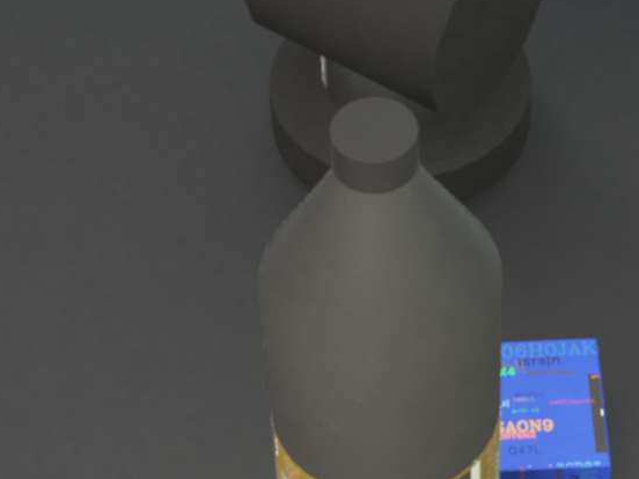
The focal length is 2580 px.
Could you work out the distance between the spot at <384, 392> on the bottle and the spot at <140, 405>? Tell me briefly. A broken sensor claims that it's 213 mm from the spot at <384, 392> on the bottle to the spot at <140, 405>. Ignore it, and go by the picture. Just about 296 mm.
